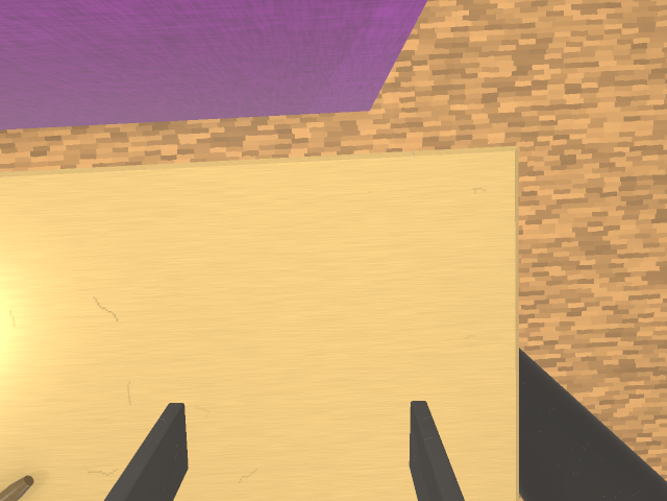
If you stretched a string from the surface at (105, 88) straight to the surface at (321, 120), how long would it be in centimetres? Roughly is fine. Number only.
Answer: 47
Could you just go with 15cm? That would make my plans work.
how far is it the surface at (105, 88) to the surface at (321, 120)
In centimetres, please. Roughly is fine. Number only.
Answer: 47
